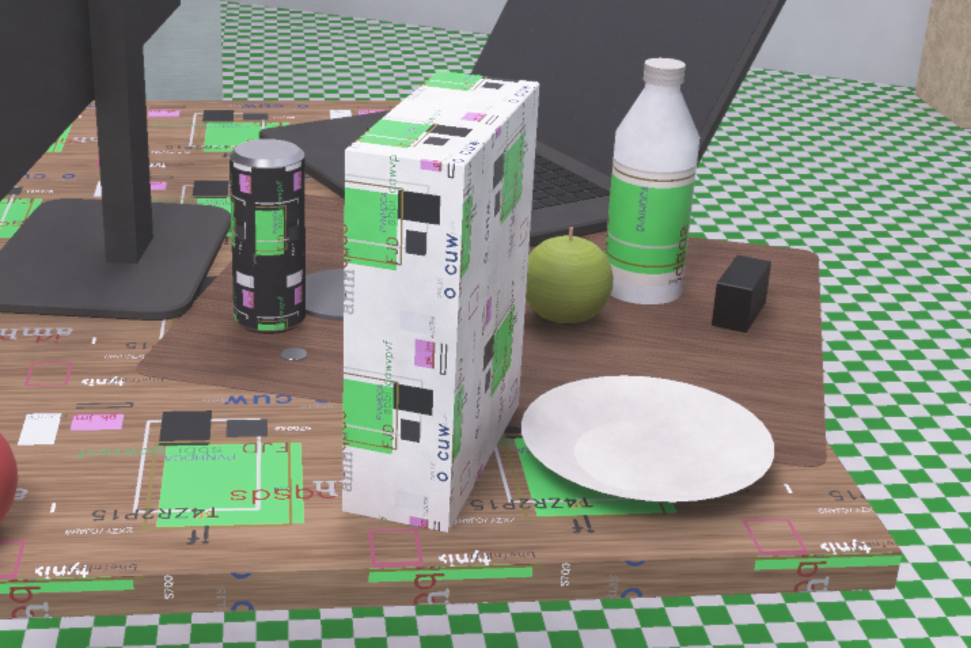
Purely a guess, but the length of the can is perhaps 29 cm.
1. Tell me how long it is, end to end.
14 cm
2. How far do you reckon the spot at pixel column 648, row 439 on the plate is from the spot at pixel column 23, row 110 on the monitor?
45.3 cm
